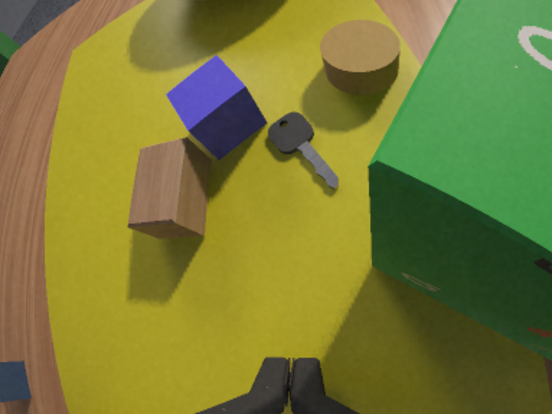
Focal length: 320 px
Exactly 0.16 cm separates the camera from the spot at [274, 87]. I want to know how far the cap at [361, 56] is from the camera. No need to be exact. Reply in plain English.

The depth is 0.13 metres.

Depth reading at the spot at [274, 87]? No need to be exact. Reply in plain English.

That 0.16 cm doesn't fit this picture. I'd estimate 0.16 metres.

